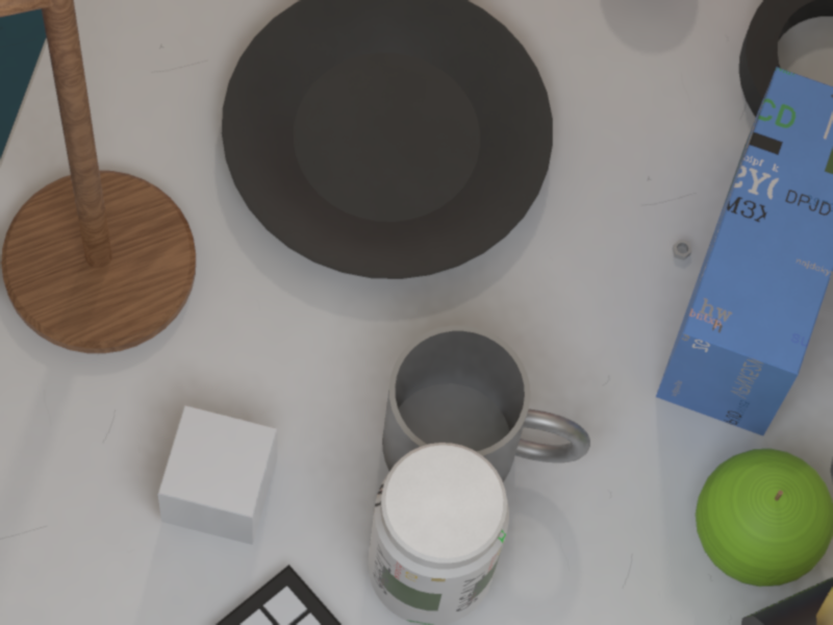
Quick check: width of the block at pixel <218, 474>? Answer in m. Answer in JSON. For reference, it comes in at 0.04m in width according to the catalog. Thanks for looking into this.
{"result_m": 0.04}
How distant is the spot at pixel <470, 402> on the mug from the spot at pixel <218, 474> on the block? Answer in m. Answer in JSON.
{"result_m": 0.11}
